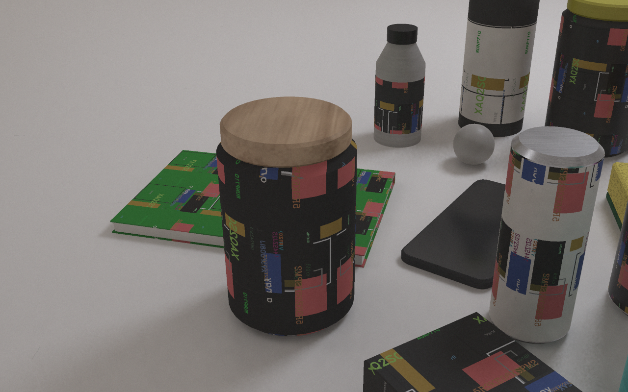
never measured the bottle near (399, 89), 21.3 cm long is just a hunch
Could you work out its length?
Around 12.4 cm.
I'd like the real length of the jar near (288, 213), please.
Around 15.6 cm.
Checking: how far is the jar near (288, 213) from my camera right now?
Around 42.2 cm.
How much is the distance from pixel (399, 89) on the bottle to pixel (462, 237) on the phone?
Around 20.2 cm.
